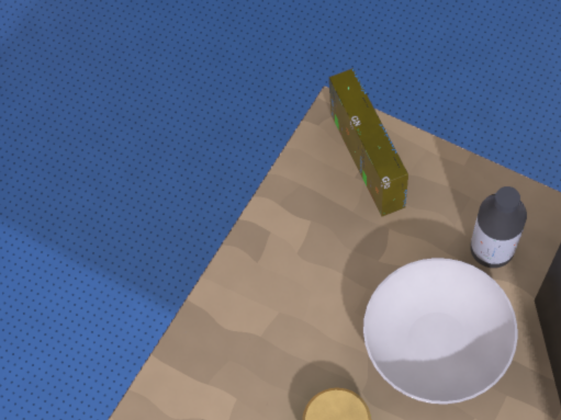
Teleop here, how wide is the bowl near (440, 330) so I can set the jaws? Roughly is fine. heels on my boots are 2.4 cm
19 cm
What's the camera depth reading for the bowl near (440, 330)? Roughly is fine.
122 cm
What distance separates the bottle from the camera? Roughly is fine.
116 cm
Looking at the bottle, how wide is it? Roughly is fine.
6 cm
